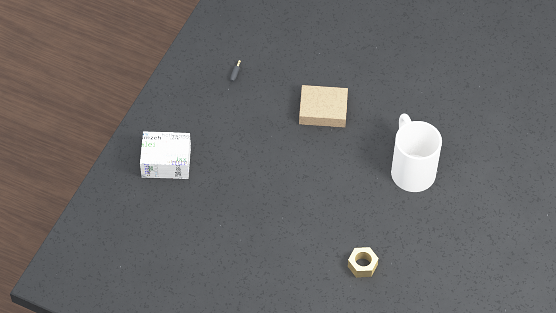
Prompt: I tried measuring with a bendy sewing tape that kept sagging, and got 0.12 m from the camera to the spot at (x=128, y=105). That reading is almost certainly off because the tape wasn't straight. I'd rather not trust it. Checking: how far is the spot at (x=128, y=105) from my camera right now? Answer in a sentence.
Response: The spot at (x=128, y=105) has a depth from the camera of 3.31 m.

